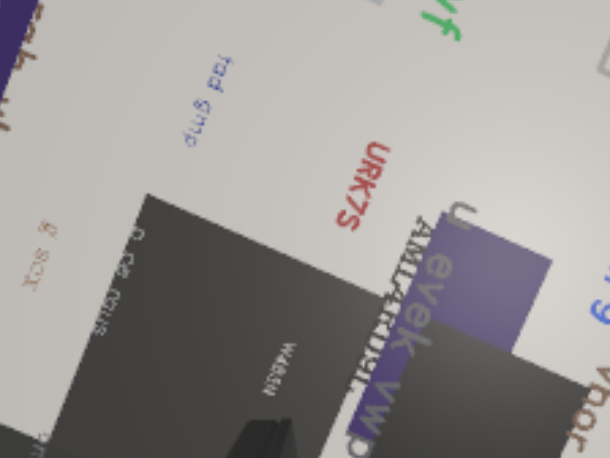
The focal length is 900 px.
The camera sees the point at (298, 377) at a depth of 19.4 centimeters.
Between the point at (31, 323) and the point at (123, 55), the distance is 5.9 centimeters.
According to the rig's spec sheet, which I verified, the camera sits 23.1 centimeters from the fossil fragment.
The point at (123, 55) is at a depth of 19.9 centimeters.
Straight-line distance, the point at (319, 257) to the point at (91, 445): 6.4 centimeters.
